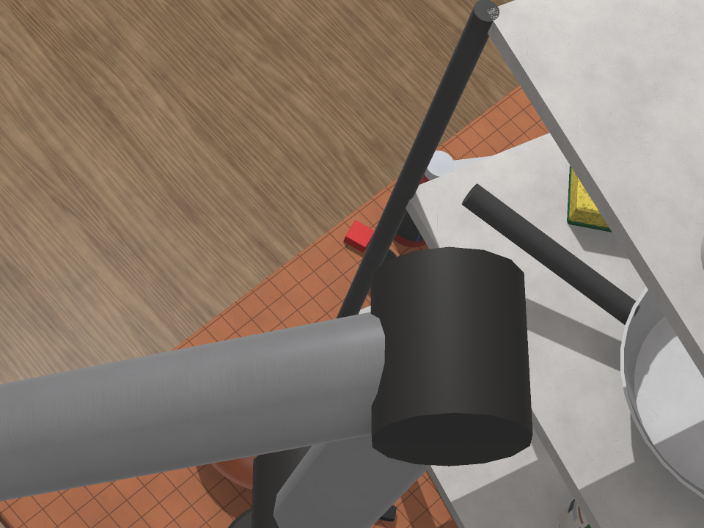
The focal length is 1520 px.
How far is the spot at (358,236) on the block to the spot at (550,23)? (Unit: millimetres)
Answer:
564
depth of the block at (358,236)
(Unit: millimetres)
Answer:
1618
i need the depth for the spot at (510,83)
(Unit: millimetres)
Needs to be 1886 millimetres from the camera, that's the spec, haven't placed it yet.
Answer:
2786
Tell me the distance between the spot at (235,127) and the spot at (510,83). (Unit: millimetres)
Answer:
524
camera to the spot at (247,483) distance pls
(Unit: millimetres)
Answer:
1468
